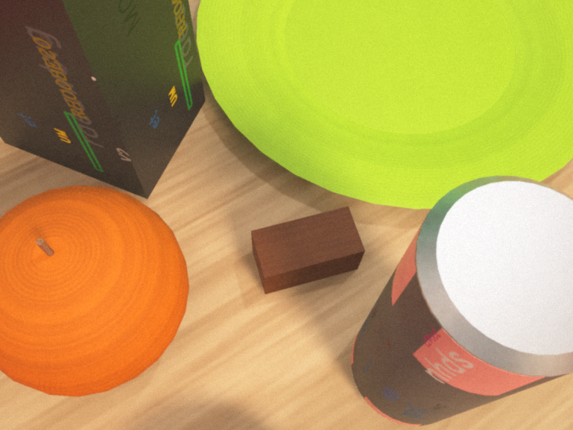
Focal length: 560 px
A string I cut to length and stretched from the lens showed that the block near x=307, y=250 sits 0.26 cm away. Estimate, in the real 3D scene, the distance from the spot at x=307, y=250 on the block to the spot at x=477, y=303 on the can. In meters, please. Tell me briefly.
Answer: Roughly 0.128 meters.
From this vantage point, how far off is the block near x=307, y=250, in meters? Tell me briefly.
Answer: Roughly 0.255 meters. The 0.26 cm figure must have the wrong number or unit.
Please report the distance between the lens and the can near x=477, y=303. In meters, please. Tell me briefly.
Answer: 0.132 meters.
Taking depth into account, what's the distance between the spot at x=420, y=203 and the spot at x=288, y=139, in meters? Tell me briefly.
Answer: Estimated: 0.075 meters.
